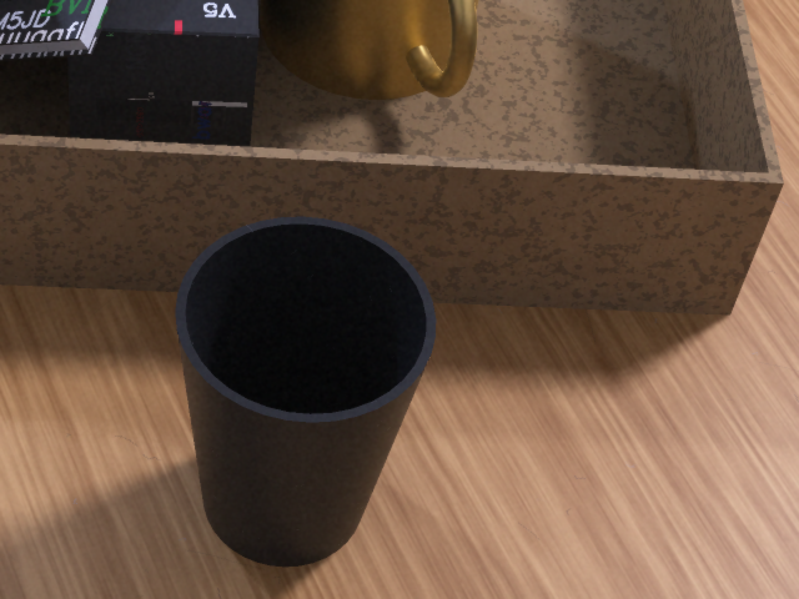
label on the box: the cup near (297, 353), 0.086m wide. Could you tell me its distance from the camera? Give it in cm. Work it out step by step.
Actual span ≈ 8.6 cm (as stated)
Edges: (188, 407), (424, 371)
Span in the image = √((424 - 188)² + (407 - 371)²) = 239 px
Focal length ≈ 1900 px
Distance from the camera = focal length · actual span / span in the image = 1900 · 8.6 / 239 = 68.4 cm
